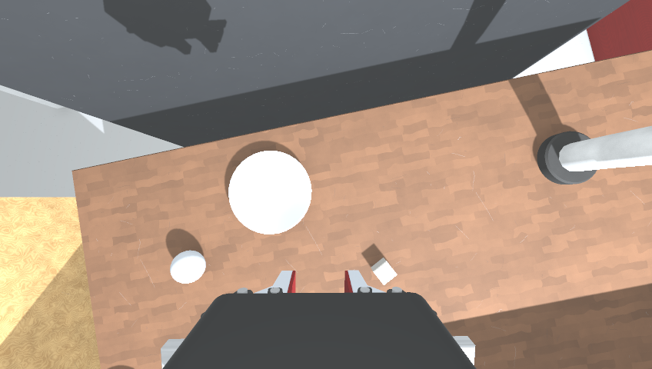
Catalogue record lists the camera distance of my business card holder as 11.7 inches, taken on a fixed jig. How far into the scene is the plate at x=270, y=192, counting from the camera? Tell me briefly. 18.1 inches.
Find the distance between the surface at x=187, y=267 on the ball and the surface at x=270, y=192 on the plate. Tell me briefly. 6.9 inches or so.
